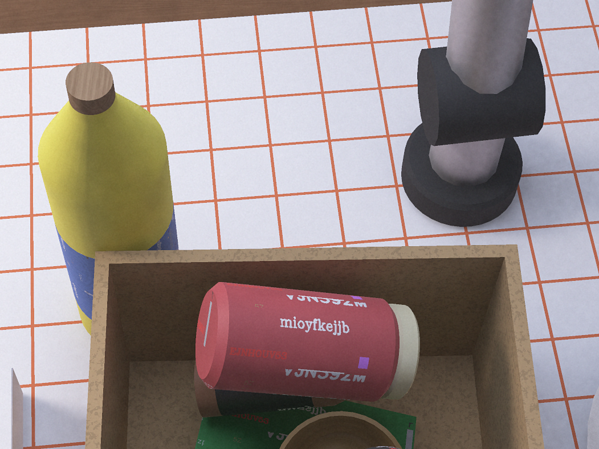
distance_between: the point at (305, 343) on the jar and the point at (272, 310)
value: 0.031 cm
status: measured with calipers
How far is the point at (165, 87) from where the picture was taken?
About 1.21 metres.

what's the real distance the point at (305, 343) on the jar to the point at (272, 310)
Roughly 0.031 metres. The 0.031 cm figure must have the wrong number or unit.

